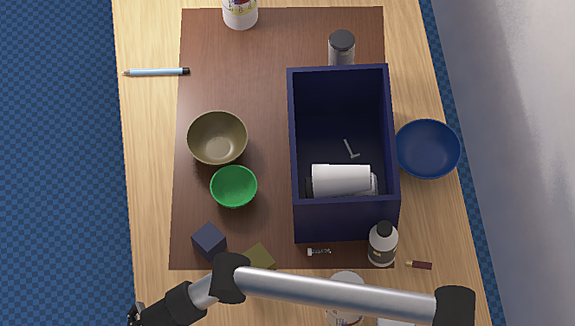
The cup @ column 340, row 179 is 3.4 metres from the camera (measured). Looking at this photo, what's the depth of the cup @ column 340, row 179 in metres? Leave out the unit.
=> 3.4
